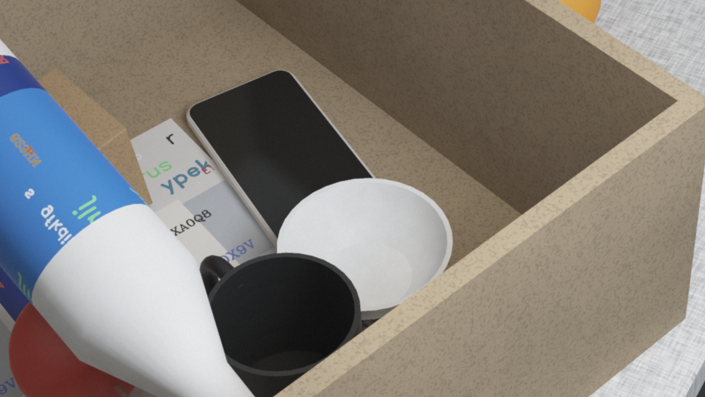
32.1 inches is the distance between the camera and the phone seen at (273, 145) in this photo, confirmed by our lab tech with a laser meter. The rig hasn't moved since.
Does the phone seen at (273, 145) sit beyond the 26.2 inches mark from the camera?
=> yes
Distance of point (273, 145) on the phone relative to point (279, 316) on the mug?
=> around 4.7 inches
